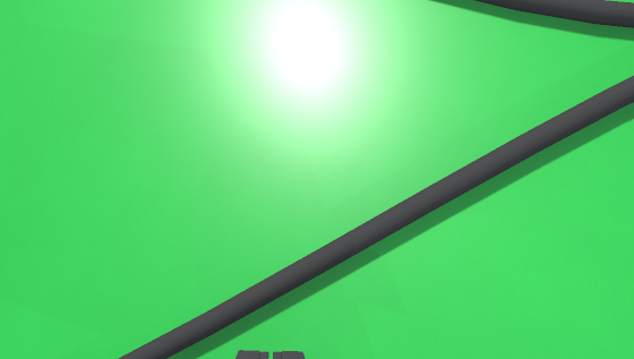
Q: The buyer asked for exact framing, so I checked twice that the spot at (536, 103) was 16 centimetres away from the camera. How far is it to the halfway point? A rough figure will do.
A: That would be 8 centimetres.
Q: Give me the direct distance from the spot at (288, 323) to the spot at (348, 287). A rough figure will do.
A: Straight-line distance, the spot at (288, 323) to the spot at (348, 287): 2 centimetres.
